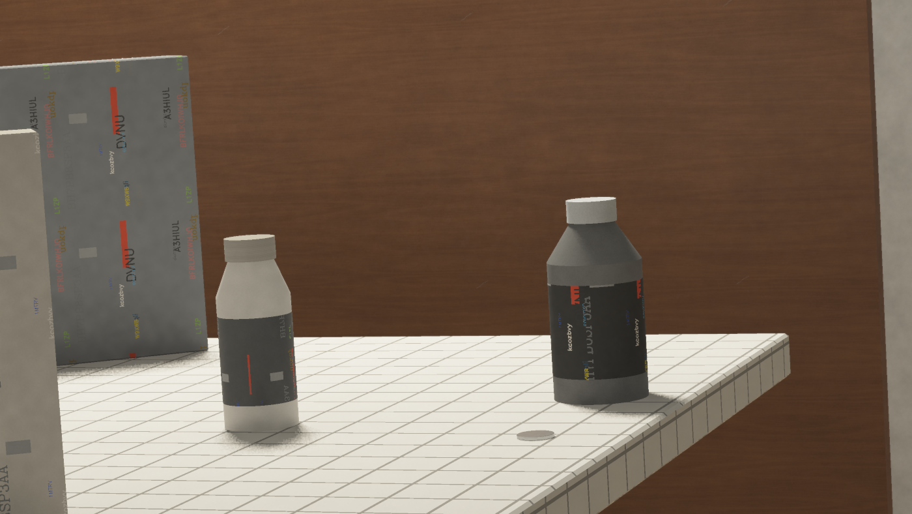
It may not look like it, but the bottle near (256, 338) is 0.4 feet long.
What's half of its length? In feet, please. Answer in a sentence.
It works out to 0.2 feet.
